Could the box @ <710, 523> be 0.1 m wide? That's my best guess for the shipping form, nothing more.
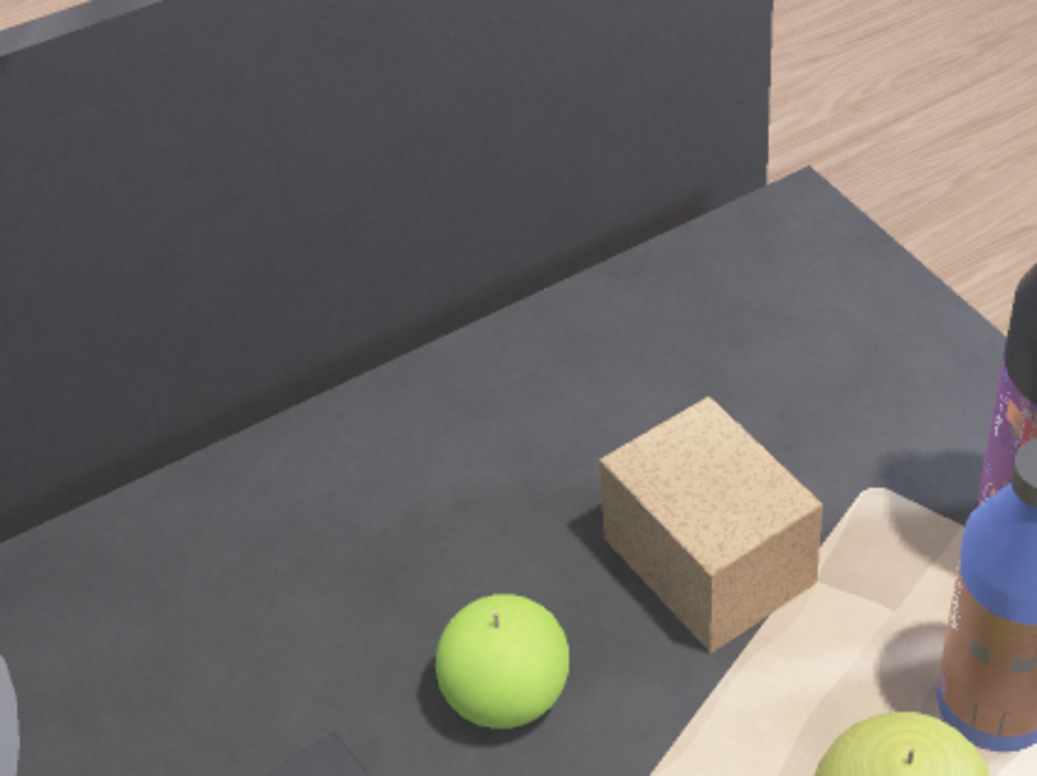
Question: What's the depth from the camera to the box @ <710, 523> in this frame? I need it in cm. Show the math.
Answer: Real span ≈ 11.4 cm
Opposite edges: (636, 438), (787, 601)
Span in the image = √((787 - 636)² + (601 - 438)²) = 222 px
Focal length ≈ 1690 px
Depth = focal length × real span / span in the image = 1690 × 11.4 / 222 = 86.8 cm
